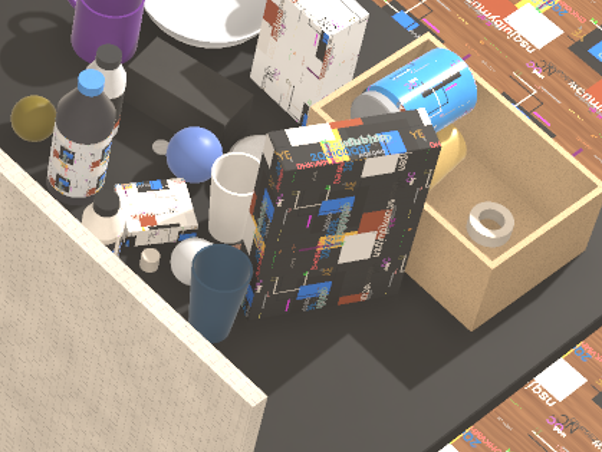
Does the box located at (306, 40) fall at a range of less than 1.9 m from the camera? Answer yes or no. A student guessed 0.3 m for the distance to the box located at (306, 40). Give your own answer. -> no
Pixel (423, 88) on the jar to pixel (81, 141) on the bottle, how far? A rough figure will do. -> Close to 0.4 m.
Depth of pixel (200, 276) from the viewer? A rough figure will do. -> Somewhere near 3.5 m.
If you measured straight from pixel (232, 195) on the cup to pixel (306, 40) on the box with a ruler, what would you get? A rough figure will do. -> ~0.2 m
